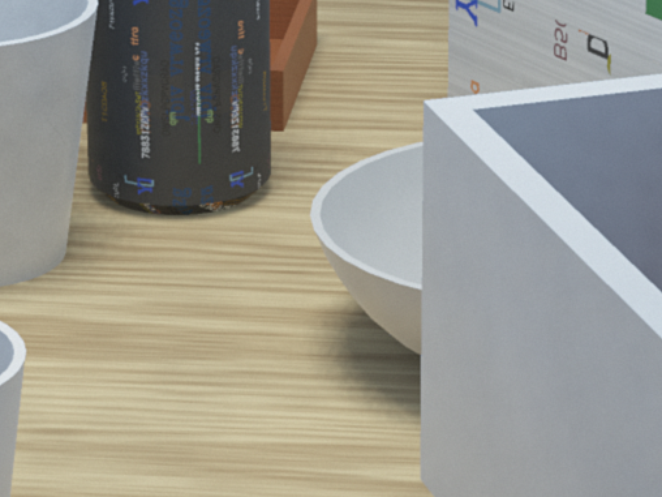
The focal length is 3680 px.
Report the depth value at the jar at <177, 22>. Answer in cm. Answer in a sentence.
It's about 126.3 centimeters away.

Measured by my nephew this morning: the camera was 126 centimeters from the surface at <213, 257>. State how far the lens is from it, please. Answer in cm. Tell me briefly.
126 centimeters from the camera.

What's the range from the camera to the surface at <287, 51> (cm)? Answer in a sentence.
The camera is 138.4 centimeters from the surface at <287, 51>.

